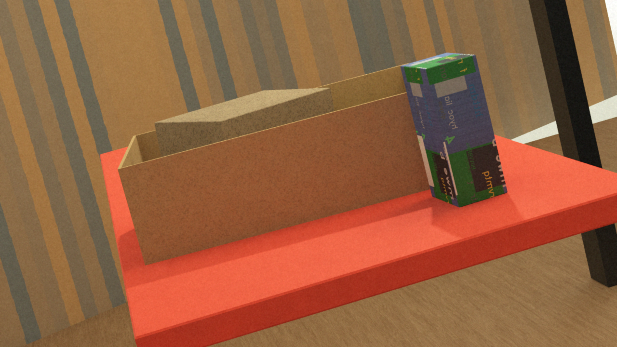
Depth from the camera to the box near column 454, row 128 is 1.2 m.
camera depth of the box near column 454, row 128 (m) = 1.2
